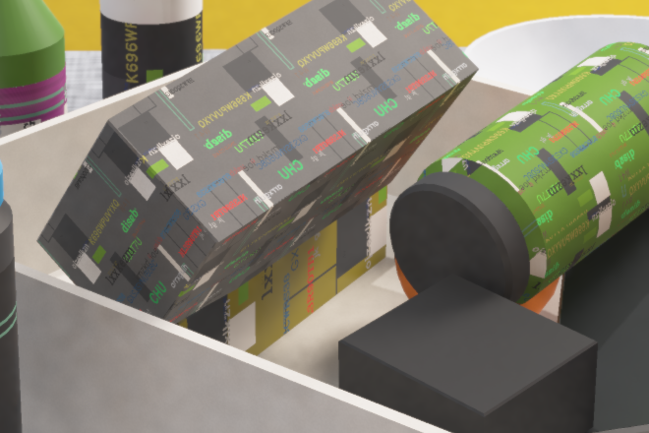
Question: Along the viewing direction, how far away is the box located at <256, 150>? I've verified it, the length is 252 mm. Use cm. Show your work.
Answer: Real size: about 25.2 cm, as given
Endpoints: (68, 276), (434, 23)
Apparent size = sqrt((434 - 68)^2 + (276 - 23)^2) = 445 px
Focal length: about 2270 px
Depth = focal length * real size / apparent size = 2270 * 25.2 / 445 = 128.5 cm
